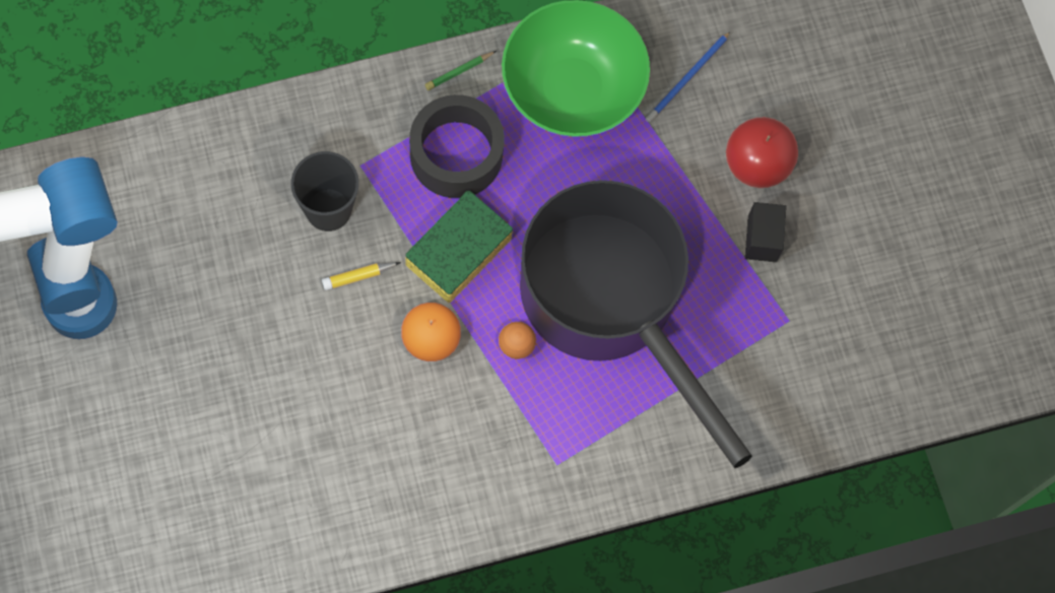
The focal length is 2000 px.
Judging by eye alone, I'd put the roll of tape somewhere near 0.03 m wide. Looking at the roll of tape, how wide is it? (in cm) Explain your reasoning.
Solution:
Distance from the camera ~ 212.3 cm
Endpoints: (409, 146), (503, 146)
Span in pixels = 503 - 409 = 94 px
Actual span = distance from the camera * span in pixels / focal length = 212.3 * 94 / 2000 = 10.0 cm
